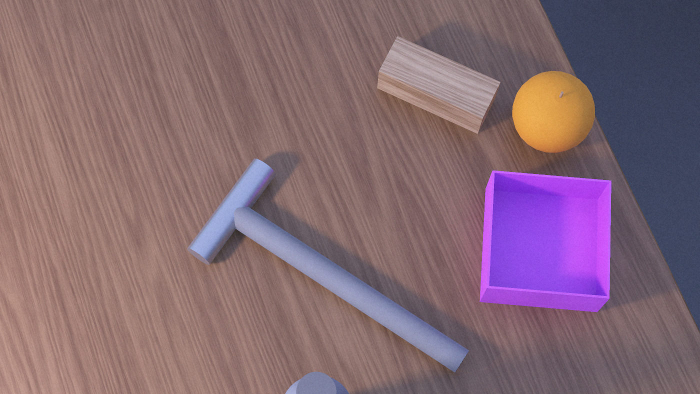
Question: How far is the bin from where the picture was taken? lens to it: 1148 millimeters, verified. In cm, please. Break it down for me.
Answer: Distance = 114.8 cm (as stated)
No estimate is needed, so the answer is 114.8 cm.
